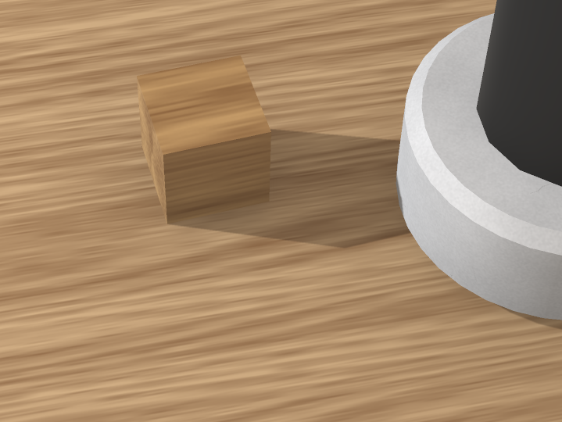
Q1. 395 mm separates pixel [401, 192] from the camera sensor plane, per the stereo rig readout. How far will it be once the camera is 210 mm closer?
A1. 185 mm

